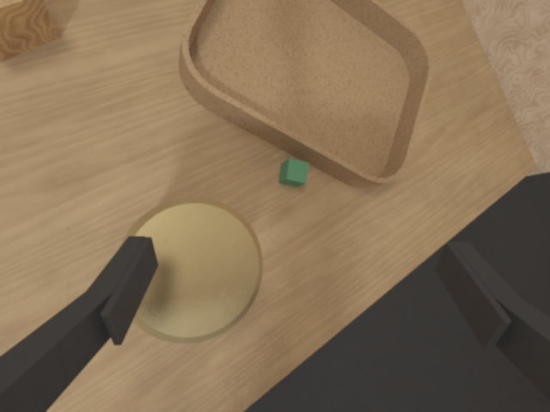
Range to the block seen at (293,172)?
Depth: 0.281 m.
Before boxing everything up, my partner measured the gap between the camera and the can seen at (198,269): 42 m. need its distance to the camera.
Roughly 0.154 m. The 42 m figure must have the wrong number or unit.
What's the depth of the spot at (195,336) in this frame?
0.15 m, roughly.
